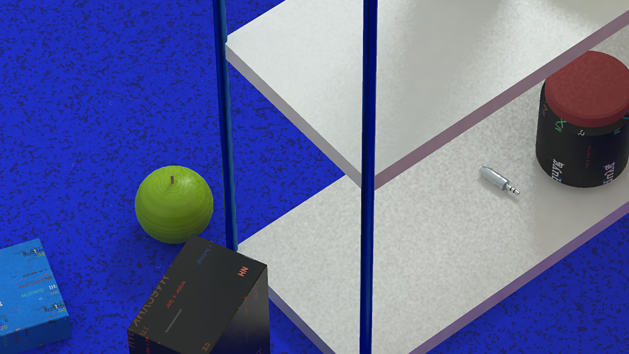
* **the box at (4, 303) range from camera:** 2.14 meters
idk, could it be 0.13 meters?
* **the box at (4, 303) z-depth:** 2.14 meters
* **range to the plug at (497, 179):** 2.21 meters
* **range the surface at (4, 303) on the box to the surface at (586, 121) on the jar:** 0.49 meters
